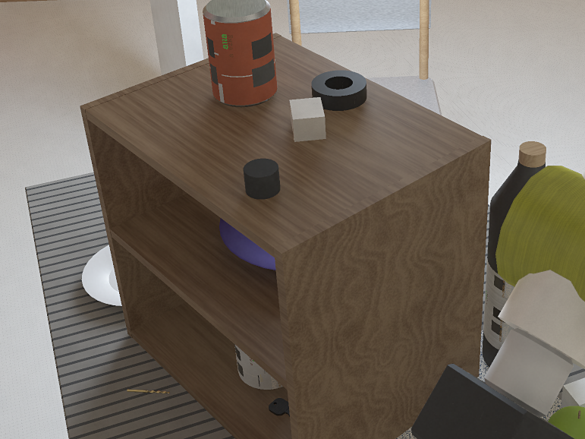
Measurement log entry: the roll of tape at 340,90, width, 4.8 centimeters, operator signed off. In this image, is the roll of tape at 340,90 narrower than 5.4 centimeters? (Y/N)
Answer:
Y
